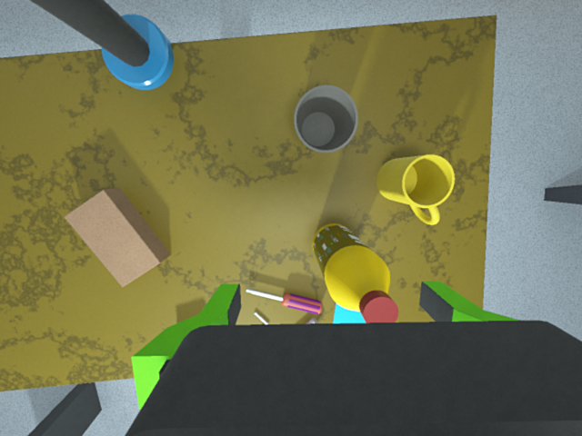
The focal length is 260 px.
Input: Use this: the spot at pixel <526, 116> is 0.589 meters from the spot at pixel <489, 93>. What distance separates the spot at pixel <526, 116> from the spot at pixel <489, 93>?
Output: The stated value is 0.589 meters.
